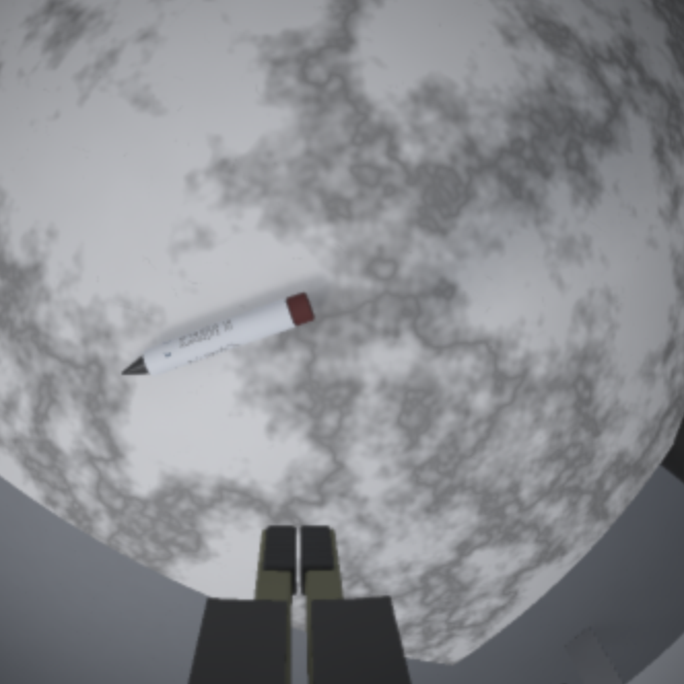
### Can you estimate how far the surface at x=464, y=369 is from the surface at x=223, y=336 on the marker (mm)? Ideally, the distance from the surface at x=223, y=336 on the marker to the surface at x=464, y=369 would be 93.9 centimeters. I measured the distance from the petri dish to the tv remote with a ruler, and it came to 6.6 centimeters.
Measured in 3D, the distance from the surface at x=223, y=336 on the marker to the surface at x=464, y=369 is 110 millimetres.

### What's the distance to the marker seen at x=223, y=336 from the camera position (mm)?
The marker seen at x=223, y=336 sits 148 millimetres from the camera.

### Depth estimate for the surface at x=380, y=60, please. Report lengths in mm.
The camera sees the surface at x=380, y=60 at a depth of 139 millimetres.

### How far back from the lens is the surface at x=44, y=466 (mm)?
The distance between the lens and the surface at x=44, y=466 is 164 millimetres.

